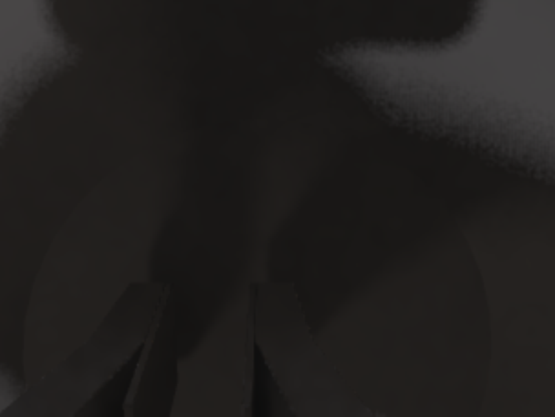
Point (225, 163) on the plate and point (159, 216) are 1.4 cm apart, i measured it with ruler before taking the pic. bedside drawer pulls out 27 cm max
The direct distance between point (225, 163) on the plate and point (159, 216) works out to 1.4 cm.
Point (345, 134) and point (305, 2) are 2.3 cm apart.
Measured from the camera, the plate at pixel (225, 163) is 11.1 cm away.
